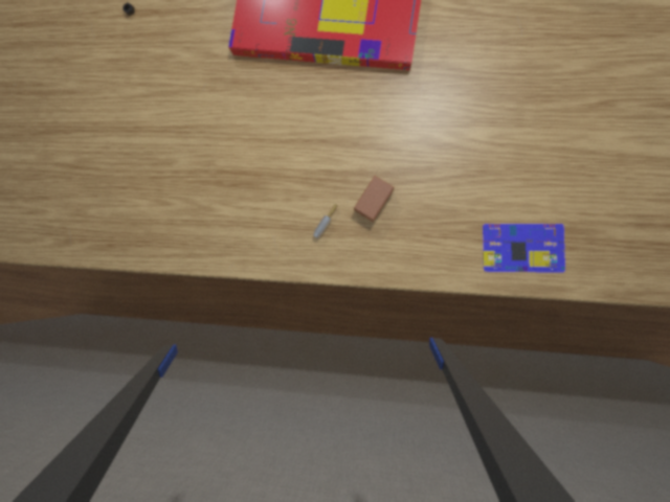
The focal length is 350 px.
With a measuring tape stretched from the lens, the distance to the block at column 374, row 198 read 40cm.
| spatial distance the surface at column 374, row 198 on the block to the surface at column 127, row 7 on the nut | 42.3cm |
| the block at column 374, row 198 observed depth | 40cm |
